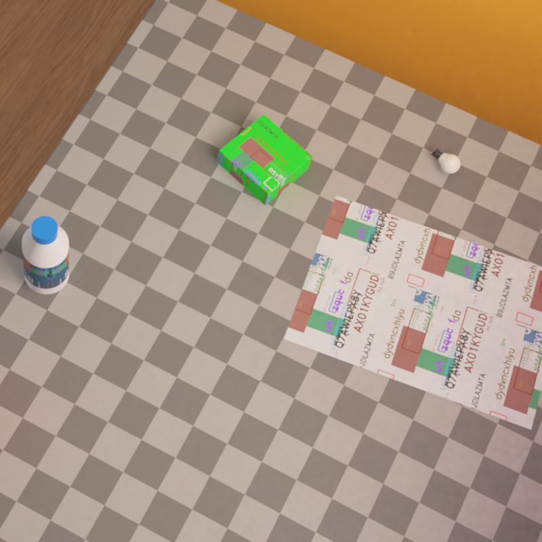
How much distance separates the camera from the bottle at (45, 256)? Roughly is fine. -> Around 1.4 metres
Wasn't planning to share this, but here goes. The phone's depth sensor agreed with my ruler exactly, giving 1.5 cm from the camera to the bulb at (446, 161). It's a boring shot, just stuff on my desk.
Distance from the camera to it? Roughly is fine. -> Roughly 1.5 metres. The 1.5 cm figure must have the wrong number or unit.
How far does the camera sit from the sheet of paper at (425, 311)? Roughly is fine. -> Around 1.5 metres
